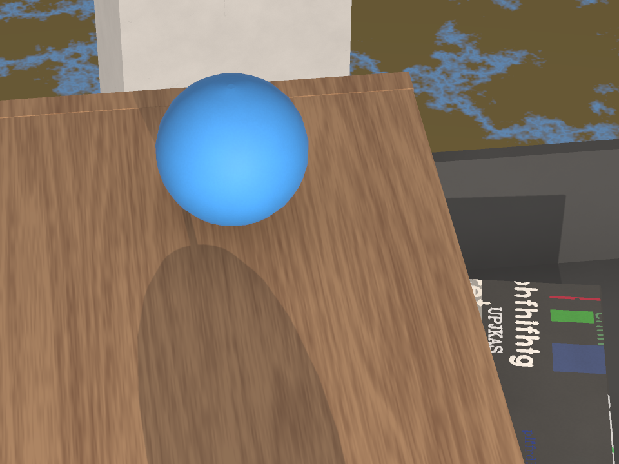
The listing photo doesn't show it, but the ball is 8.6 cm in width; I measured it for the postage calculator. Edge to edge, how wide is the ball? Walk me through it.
True span = 8.6 cm (from the question)
There's nothing to calculate: the width is 8.6 cm.
